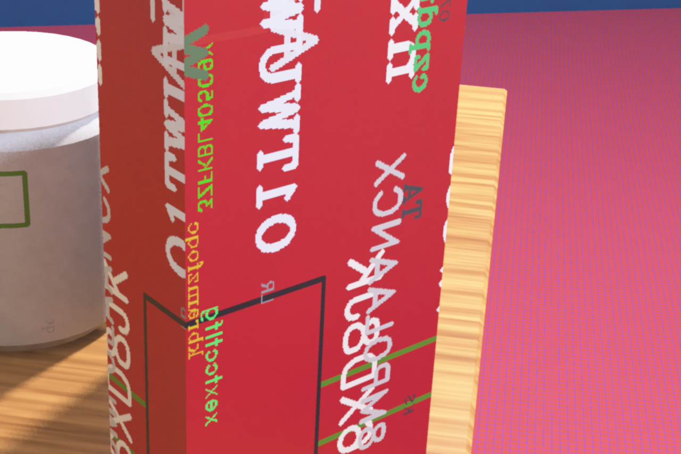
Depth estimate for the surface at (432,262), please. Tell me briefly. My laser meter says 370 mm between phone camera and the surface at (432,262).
370 mm, going by the figure you gave.
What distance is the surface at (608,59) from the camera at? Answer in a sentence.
It's 3837 mm away.
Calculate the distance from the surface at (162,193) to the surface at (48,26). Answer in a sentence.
It comes to 3718 mm.
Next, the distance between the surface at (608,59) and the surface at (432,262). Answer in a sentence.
It comes to 3593 mm.
